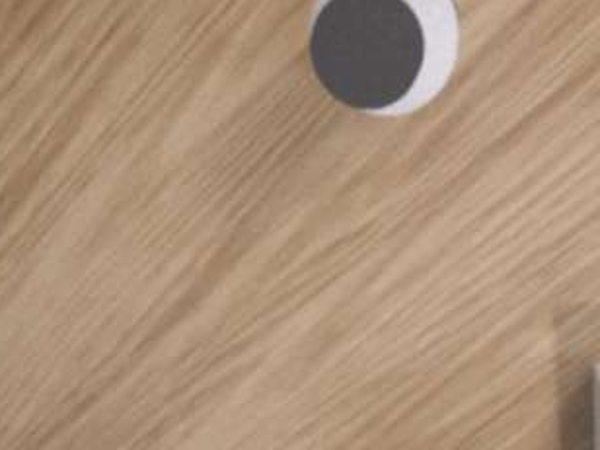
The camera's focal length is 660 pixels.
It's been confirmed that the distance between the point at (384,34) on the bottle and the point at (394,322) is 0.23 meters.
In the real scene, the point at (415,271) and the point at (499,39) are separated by 0.13 meters, point to point.
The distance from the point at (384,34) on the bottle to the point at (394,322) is 0.23 meters.
